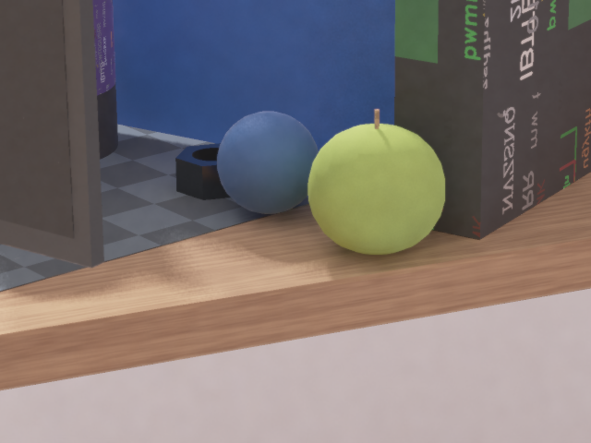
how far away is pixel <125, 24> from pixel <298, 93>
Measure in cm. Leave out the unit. 13
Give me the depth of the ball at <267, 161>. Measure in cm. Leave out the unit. 113.3
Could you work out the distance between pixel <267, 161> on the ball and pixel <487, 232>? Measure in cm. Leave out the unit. 12.4
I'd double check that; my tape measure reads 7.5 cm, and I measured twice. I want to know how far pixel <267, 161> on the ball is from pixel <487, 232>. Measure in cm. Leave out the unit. 7.5
